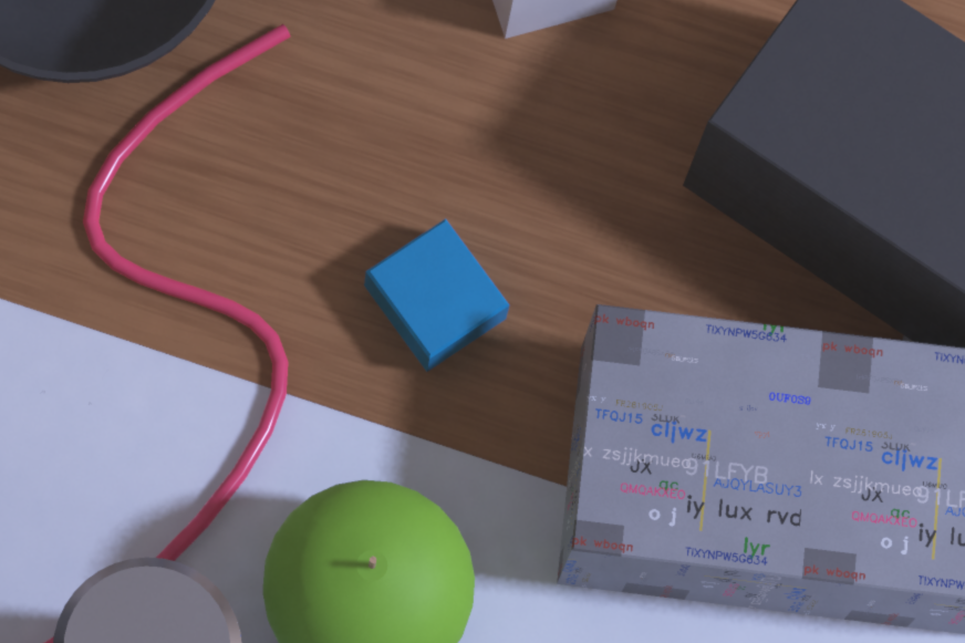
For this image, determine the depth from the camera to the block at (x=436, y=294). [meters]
approx. 1.35 m
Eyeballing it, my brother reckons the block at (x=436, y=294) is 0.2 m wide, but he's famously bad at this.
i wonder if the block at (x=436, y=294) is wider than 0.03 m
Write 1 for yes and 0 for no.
1
